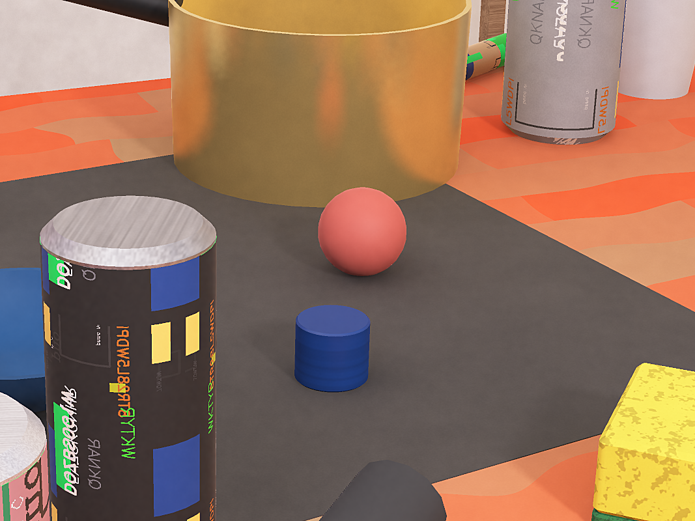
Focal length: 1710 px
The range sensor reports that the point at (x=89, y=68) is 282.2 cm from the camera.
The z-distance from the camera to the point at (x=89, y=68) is 282.2 cm.
